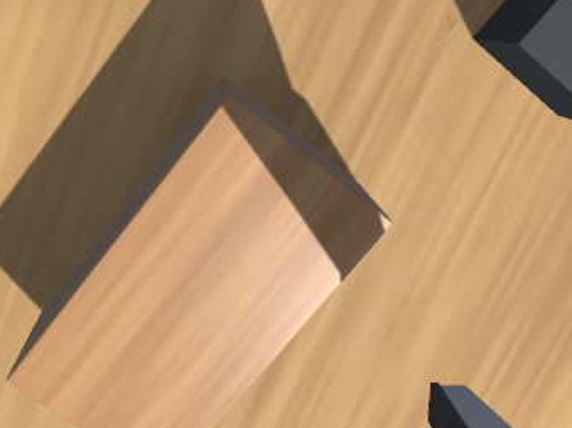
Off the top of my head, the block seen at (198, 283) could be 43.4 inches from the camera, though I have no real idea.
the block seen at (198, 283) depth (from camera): 6.7 inches
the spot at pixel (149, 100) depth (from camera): 7.9 inches
